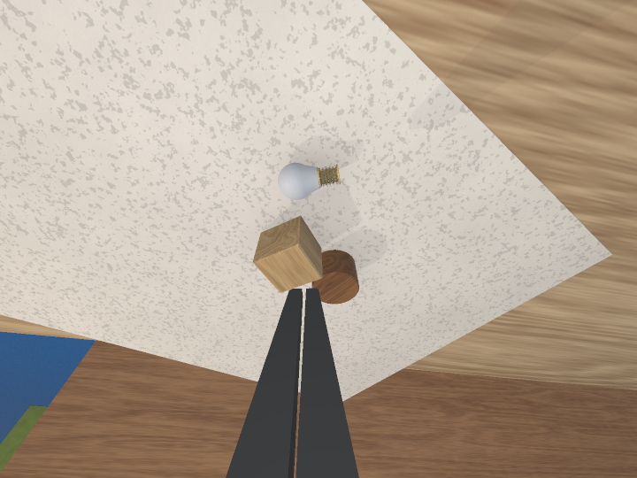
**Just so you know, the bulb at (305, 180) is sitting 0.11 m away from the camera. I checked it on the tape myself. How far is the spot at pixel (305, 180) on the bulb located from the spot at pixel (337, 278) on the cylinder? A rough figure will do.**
It comes to 0.06 m.

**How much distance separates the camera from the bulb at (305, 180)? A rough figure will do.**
Depth: 0.11 m.

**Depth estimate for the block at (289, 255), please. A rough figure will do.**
The depth is 0.12 m.

